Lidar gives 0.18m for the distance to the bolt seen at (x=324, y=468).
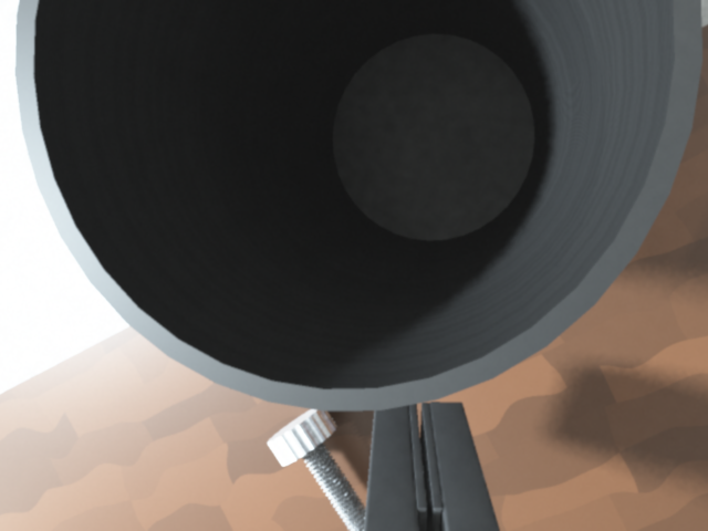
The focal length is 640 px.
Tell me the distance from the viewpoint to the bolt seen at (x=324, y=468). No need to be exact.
0.18m
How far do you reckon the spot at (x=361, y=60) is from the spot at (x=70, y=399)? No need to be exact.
0.14m
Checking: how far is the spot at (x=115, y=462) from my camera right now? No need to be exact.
0.21m
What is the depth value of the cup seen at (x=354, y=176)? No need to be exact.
0.18m
